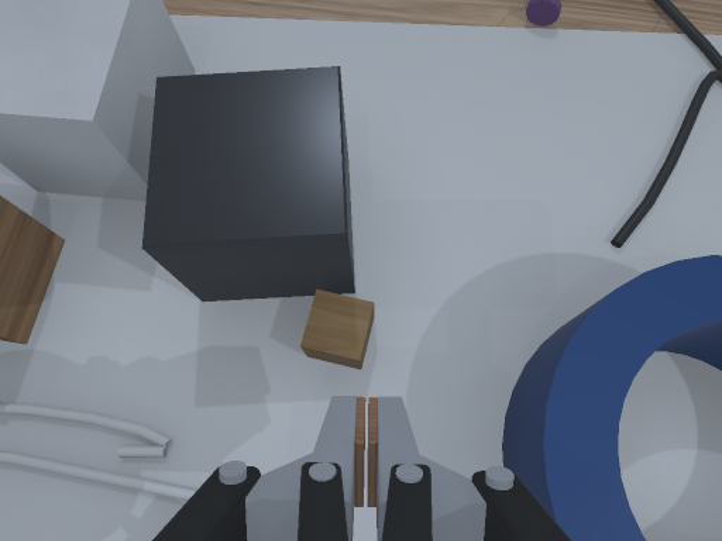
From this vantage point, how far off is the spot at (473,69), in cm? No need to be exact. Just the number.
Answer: 23
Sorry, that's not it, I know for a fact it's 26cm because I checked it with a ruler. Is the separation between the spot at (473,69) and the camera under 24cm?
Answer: no
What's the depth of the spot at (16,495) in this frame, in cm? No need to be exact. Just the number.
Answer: 20
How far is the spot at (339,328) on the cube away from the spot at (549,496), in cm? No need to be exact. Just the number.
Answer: 9
